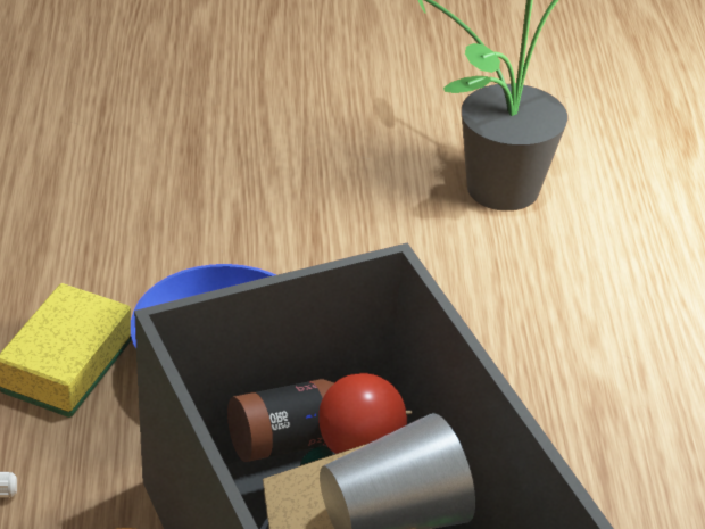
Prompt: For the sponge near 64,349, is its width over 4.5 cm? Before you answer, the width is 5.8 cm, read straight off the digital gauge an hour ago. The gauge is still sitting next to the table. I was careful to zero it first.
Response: yes

